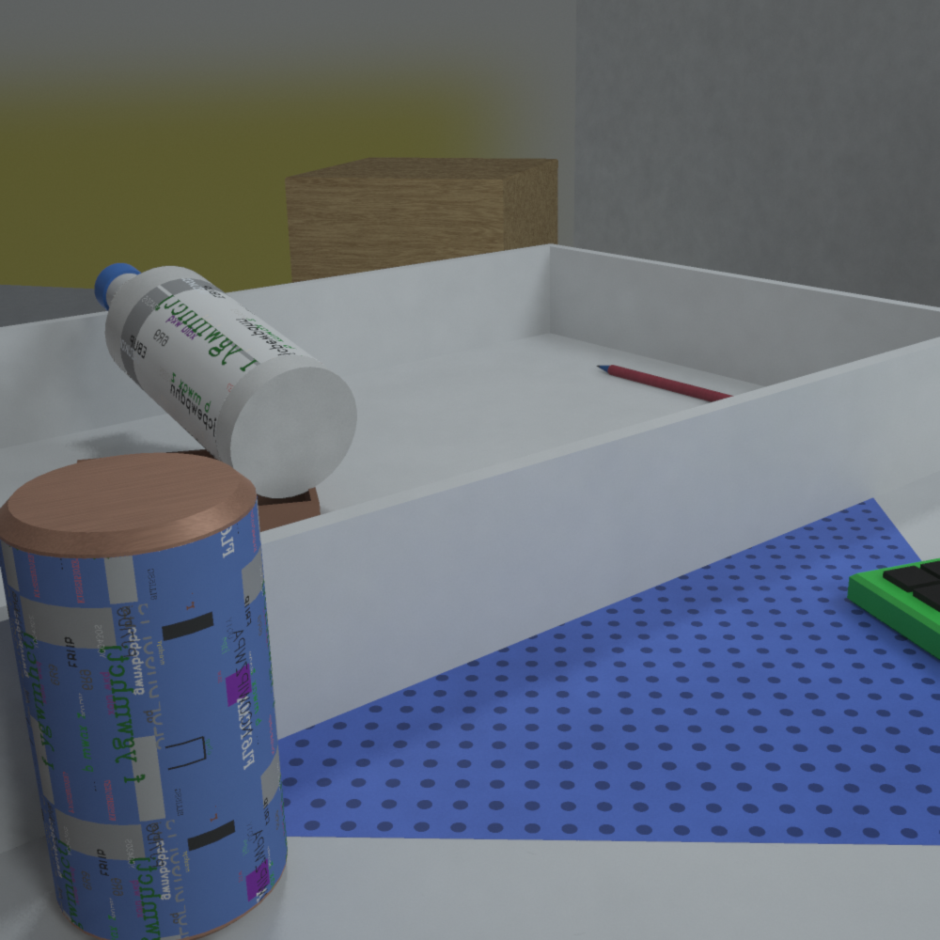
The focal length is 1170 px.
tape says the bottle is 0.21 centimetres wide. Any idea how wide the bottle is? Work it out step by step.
0.21 centimetres can't be right, so I'll go by the picture.
Distance ≈ 58.5 cm
Edge pixels: (176, 420), (261, 319)
Apparent span = √((261 - 176)² + (420 - 319)²) = 132 px
True span = distance · apparent span / focal length = 58.5 · 132 / 1170 = 6.6 cm
